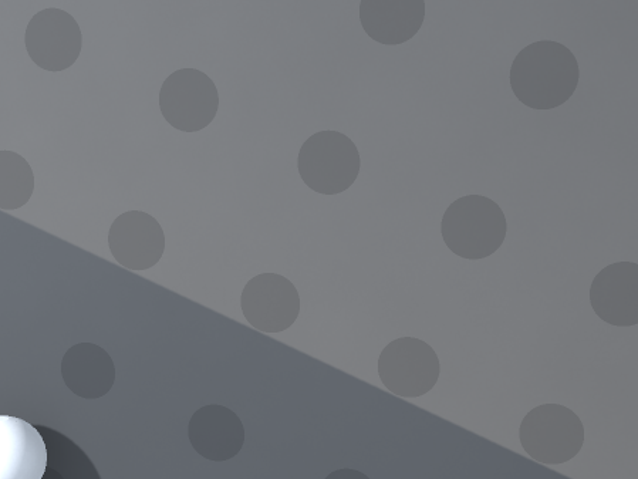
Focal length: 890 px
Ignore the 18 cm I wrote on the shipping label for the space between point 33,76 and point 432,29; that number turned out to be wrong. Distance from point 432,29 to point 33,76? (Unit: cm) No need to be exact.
11 cm
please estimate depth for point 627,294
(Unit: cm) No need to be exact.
23 cm
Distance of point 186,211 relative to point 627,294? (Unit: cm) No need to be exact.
12 cm
